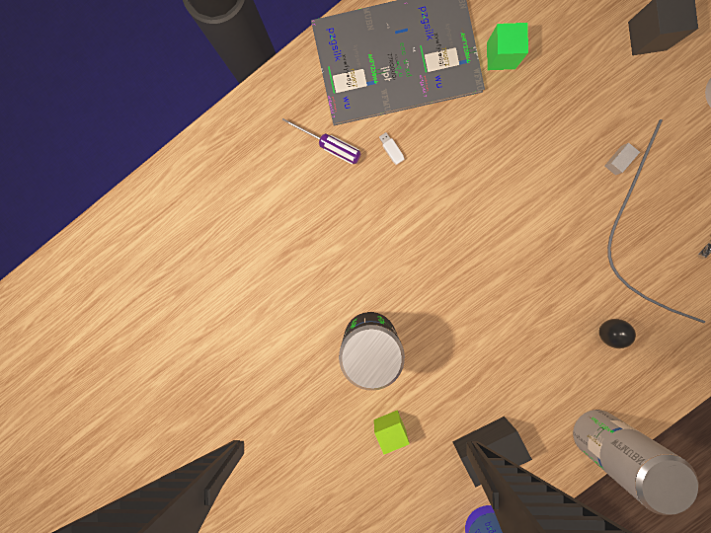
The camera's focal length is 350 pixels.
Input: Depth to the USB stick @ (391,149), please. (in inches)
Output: 19.2 in
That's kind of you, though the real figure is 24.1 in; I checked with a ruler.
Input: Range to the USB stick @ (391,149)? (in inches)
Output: 24.1 in
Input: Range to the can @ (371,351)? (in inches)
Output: 19.3 in
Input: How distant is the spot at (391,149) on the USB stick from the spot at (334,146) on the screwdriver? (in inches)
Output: 3.9 in
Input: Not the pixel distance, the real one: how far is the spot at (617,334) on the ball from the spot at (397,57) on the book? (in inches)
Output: 23.3 in
